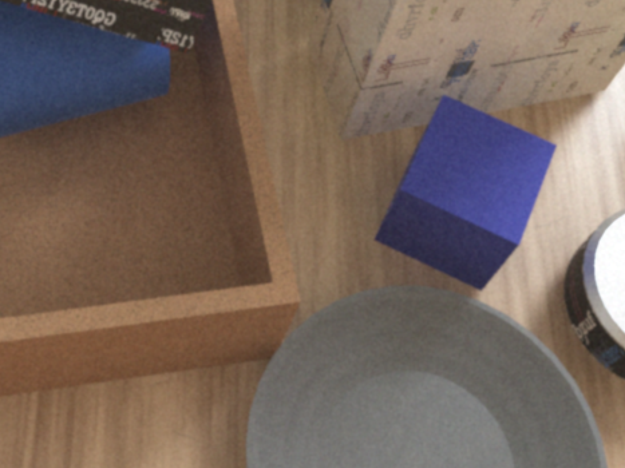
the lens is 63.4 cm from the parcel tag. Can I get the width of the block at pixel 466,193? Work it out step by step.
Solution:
Depth: about 52.9 cm
Endpoints: (407, 167), (527, 221)
Apparent size = sqrt((527 - 407)^2 + (221 - 167)^2) = 132 px
Focal length: about 1160 px
Real size = depth * apparent size / focal length = 52.9 * 132 / 1160 = 6.0 cm
